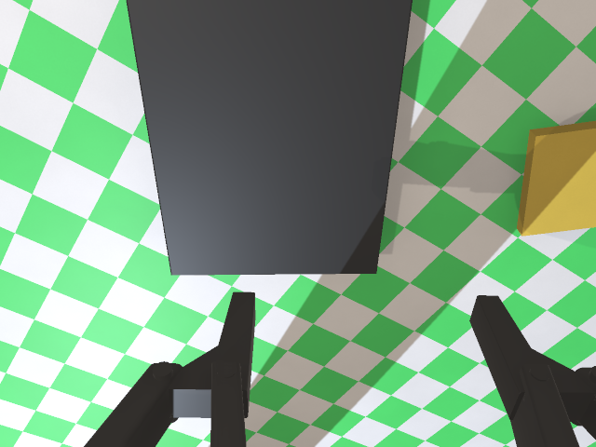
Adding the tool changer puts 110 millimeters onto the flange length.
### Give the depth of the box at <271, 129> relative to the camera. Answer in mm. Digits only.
244

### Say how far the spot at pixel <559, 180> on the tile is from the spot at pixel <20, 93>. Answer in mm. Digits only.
287

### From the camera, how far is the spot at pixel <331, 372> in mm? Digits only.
386

